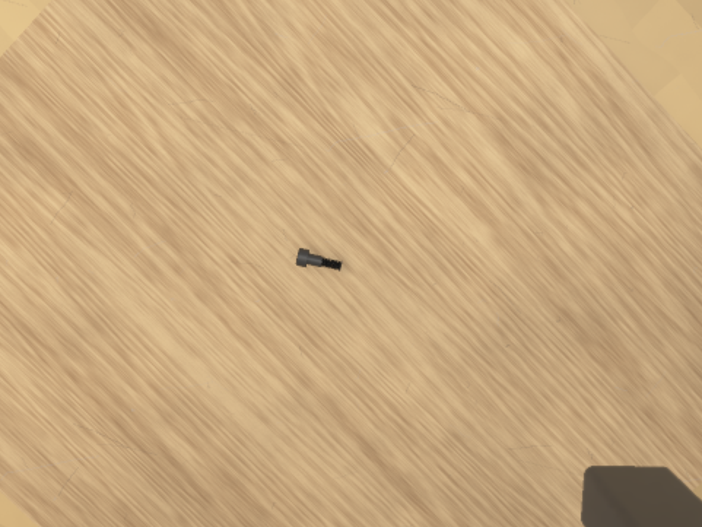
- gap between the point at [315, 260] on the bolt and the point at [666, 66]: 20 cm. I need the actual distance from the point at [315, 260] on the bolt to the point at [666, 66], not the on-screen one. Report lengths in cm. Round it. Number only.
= 20
